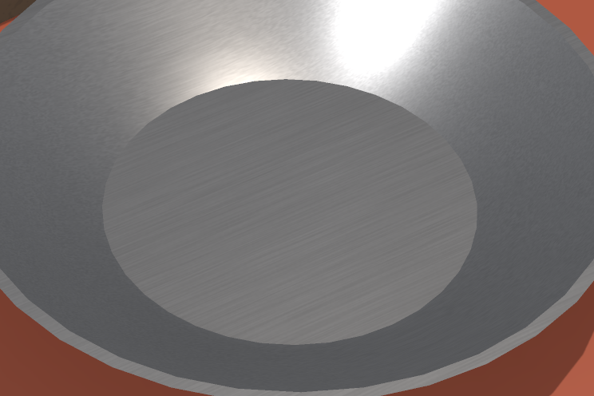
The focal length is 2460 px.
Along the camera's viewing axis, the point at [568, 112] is 21.9 inches out.
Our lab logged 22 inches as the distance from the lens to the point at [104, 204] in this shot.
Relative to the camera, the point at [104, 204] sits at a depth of 22 inches.
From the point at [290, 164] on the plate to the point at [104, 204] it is 1.7 inches.
